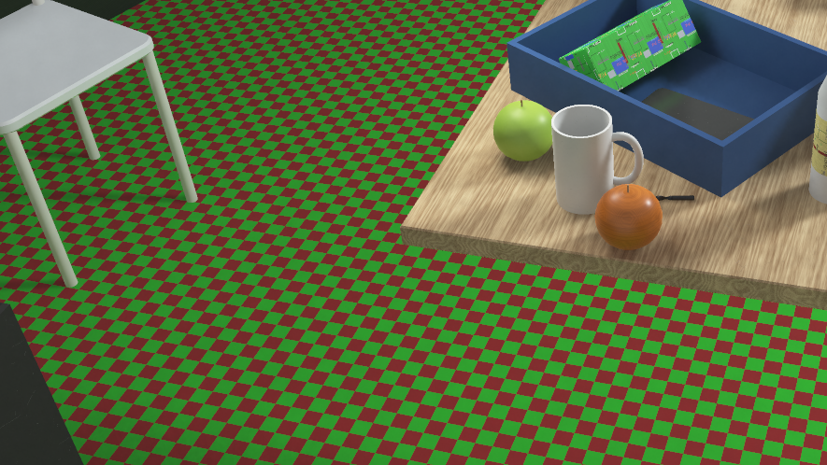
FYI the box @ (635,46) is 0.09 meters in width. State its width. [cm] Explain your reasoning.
Actual span = 9.0 cm, as given
There's nothing to calculate: the width is 9.0 cm.
